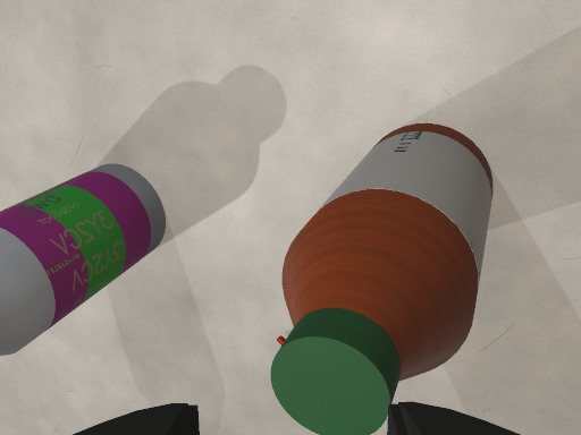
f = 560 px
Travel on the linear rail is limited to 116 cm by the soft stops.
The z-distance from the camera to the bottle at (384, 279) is 14.7 cm.
